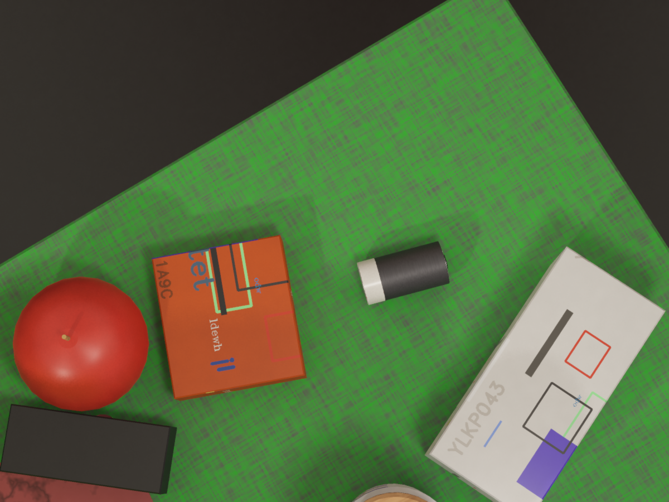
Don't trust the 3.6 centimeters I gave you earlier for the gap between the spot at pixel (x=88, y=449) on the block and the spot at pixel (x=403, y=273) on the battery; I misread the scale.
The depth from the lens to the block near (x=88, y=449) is 82.4 centimeters.
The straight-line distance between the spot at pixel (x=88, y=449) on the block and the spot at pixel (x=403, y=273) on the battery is 20.8 centimeters.
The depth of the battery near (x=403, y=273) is 83.6 centimeters.
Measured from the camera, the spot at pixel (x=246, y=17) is 175.9 centimeters away.
